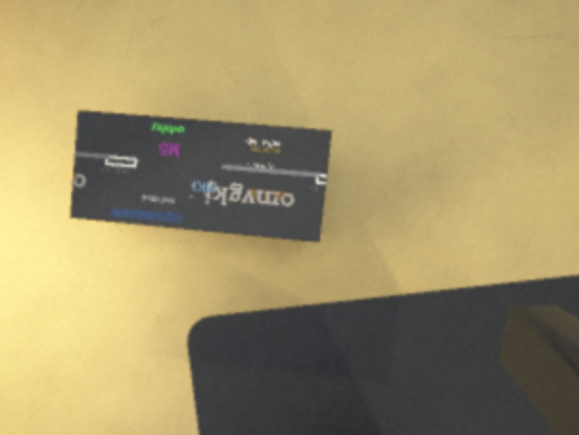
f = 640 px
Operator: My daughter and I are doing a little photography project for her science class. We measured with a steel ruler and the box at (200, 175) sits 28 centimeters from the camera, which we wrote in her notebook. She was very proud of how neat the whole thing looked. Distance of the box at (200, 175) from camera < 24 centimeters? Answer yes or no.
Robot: no
